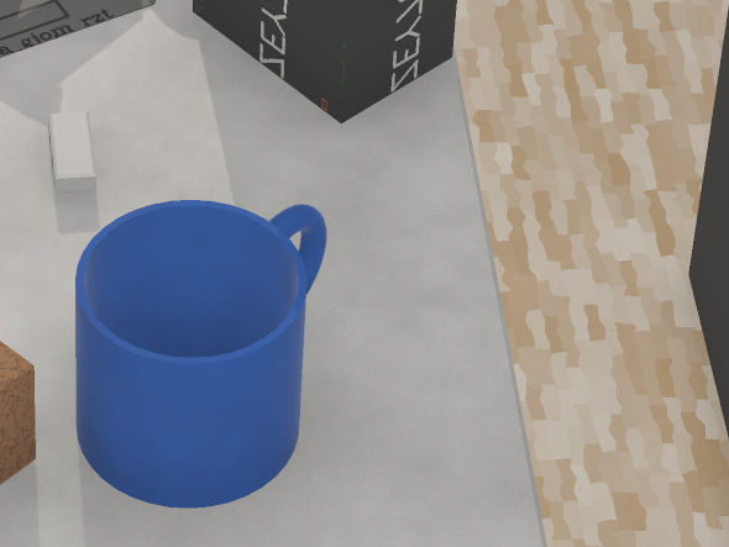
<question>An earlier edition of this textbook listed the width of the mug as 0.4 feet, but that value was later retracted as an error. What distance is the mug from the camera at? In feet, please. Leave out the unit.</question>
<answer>4.4</answer>
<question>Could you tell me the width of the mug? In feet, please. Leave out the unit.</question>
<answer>0.3</answer>
